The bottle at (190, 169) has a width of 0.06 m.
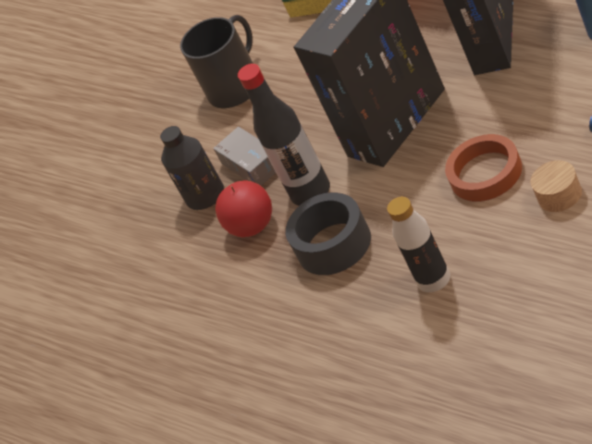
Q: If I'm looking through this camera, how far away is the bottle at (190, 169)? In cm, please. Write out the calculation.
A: True span ≈ 6.0 cm (from the question)
Opposite edges: (170, 177), (207, 156)
Span in pixels = √((207 − 170)² + (177 − 156)²) = 43 px
Focal length ≈ 2030 px
Depth = focal length × true span / span in pixels = 2030 × 6.0 / 43 = 283.3 cm
